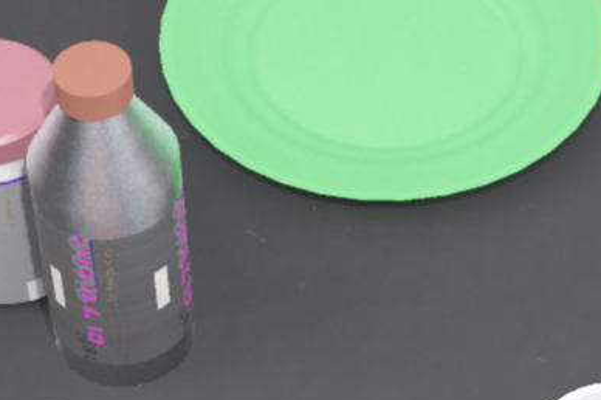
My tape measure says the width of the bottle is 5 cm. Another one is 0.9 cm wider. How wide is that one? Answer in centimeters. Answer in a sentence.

That would be 5.9 cm.

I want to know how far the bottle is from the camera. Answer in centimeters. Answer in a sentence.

That's 78.3 cm.

